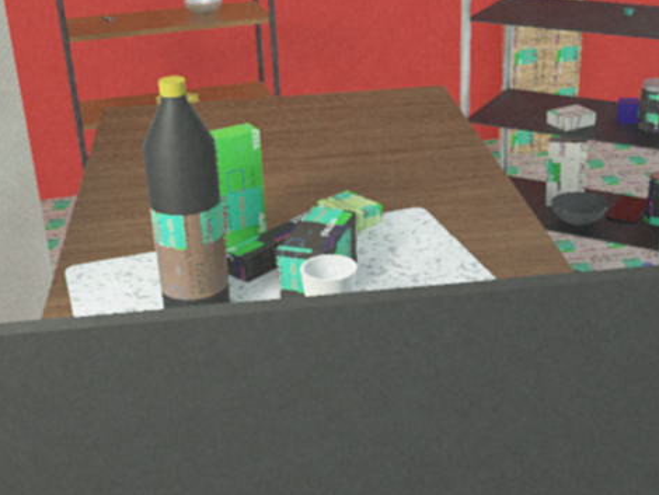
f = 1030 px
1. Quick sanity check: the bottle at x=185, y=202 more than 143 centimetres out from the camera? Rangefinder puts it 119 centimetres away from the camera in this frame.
no
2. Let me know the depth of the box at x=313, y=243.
roughly 128 centimetres
